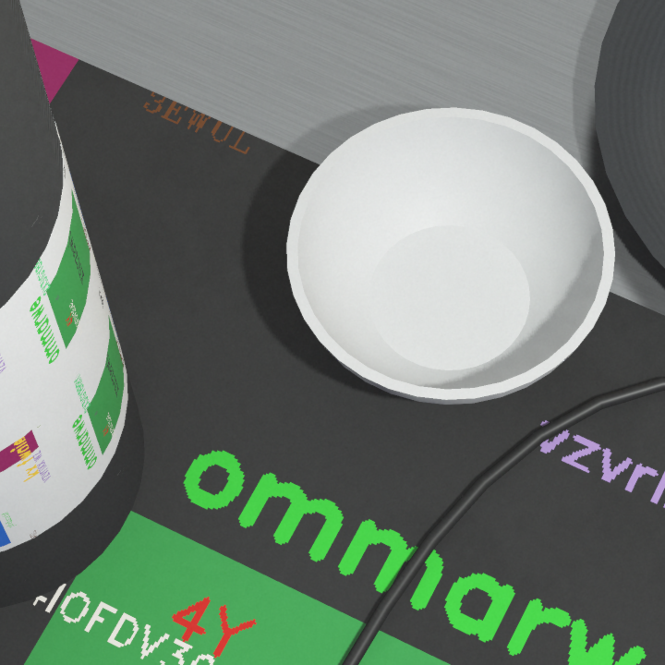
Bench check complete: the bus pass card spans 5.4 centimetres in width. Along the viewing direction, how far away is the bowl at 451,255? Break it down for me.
Real size ≈ 8.8 cm
Opposite edges: (342, 145), (560, 363)
Size in the image = √((560 - 342)² + (363 - 145)²) = 308 px
Focal length ≈ 2220 px
Distance = focal length × real size / size in the image = 2220 × 8.8 / 308 = 63.4 cm
